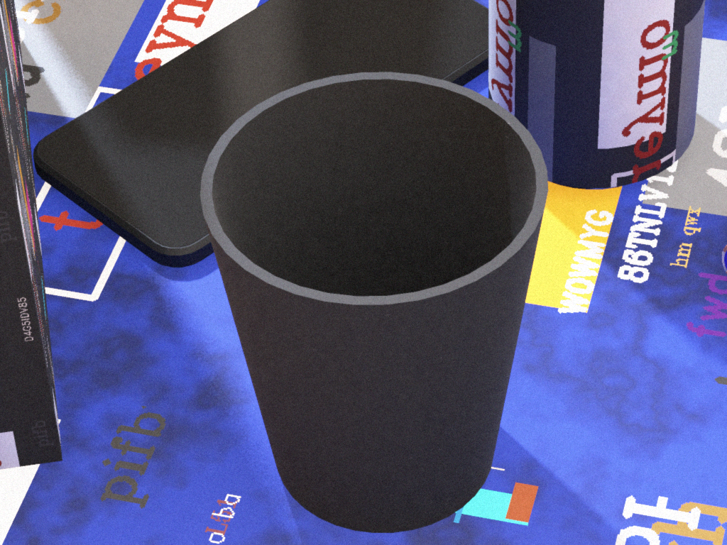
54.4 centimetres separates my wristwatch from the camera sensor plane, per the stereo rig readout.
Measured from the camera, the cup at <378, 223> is 67.8 centimetres away.
